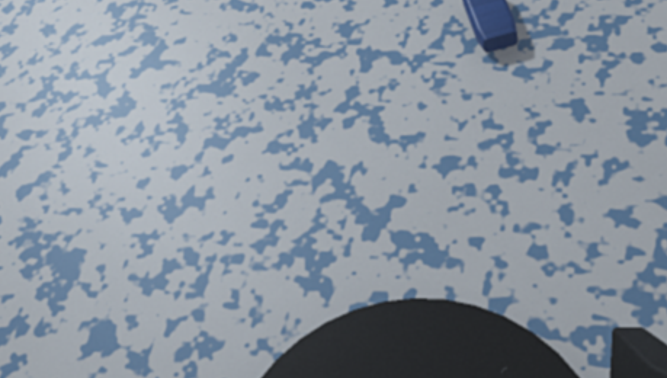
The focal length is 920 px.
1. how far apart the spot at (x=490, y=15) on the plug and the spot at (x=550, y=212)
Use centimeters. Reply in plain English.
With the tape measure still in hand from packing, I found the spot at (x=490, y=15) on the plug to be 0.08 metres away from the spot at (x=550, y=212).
8 cm
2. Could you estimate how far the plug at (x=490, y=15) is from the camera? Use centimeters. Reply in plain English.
Depth: 31.4 cm.
